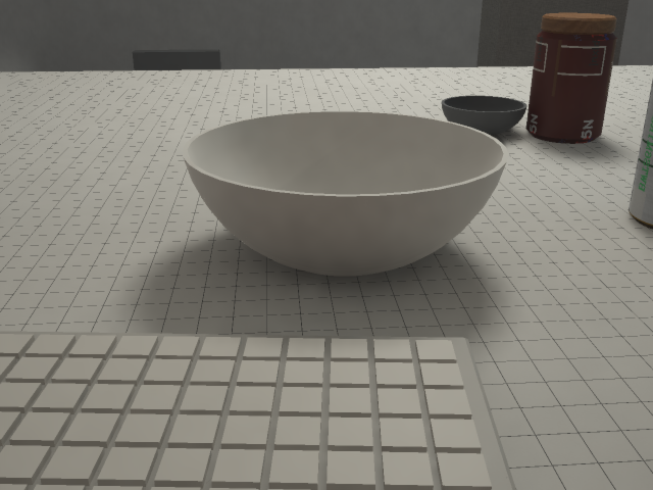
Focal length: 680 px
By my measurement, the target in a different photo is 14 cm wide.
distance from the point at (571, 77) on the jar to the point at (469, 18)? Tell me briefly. Roughly 306.2 cm in a straight line.
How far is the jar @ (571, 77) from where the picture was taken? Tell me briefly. Depth: 66.5 cm.
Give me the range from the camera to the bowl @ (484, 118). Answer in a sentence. It's about 69.6 cm away.
